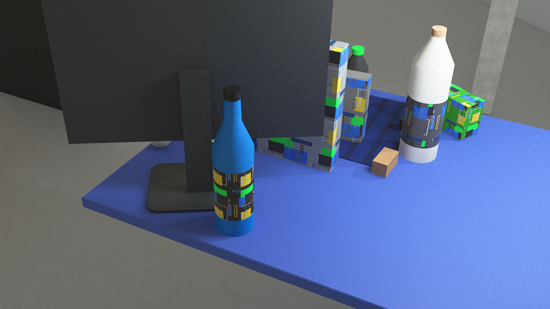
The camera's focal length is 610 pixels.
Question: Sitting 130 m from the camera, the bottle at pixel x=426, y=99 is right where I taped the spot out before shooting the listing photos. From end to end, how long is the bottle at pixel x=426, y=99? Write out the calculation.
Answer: 130 m can't be right, so I'll go by the picture.
Distance from the camera ~ 134.1 cm
Opposite edges: (414, 161), (440, 25)
Apparent span = sqrt((440 - 414)**2 + (161 - 25)**2) = 138 px
Real span = distance from the camera * apparent span / focal length = 134.1 * 138 / 610 = 30.3 cm
